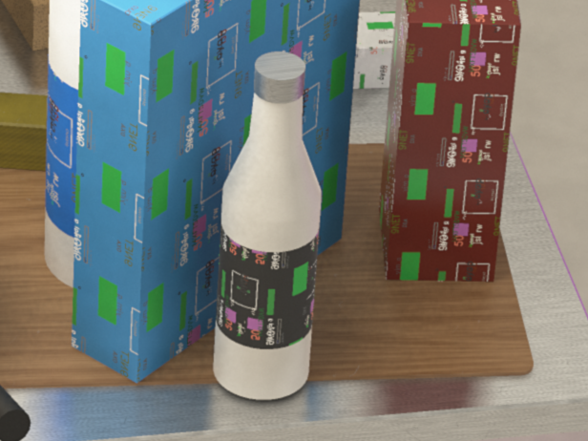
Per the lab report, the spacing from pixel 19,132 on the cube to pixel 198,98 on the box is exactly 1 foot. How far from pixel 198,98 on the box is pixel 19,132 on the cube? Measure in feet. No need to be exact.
1 foot.

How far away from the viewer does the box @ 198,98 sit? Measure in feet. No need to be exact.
9 feet.

